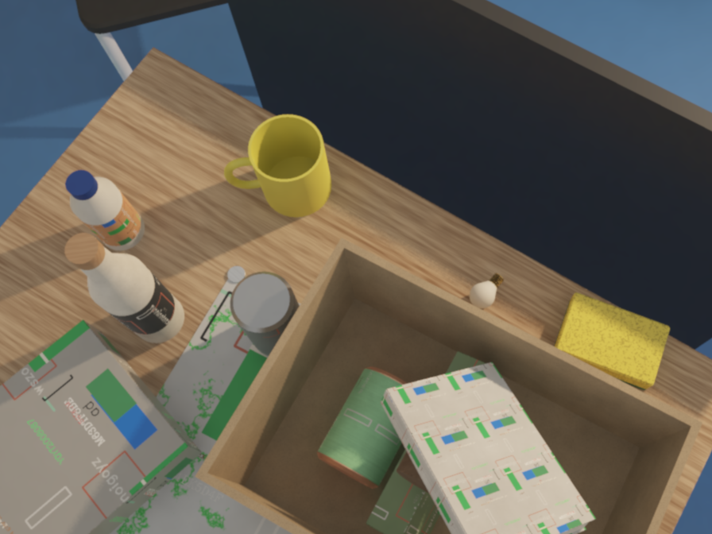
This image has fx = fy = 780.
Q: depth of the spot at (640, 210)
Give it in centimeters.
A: 100
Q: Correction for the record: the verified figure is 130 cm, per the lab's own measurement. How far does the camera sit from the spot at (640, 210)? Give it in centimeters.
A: 130
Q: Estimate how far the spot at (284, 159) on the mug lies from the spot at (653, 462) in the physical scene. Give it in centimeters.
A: 73
